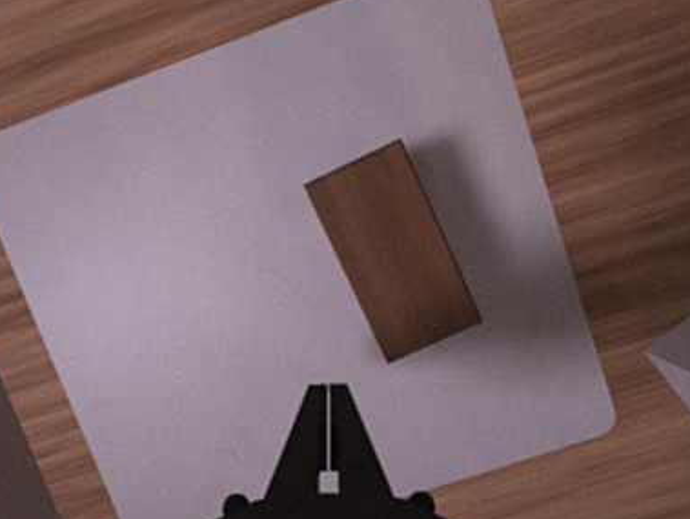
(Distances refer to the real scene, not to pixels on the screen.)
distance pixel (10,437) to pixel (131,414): 482 mm.
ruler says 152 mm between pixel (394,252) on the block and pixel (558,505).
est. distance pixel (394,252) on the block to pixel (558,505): 152 mm.
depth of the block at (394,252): 134 mm.
